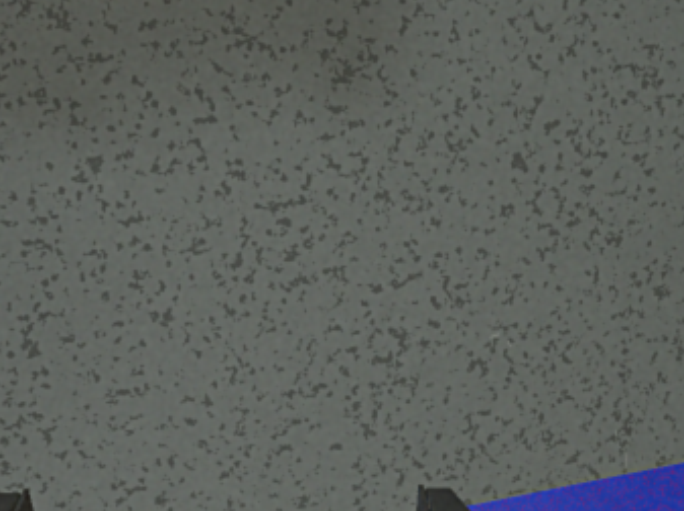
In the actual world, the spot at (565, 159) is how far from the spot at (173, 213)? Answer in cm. 12.4
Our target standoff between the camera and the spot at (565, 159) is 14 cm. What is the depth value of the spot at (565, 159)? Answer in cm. 23.1
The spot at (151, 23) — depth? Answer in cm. 19.1
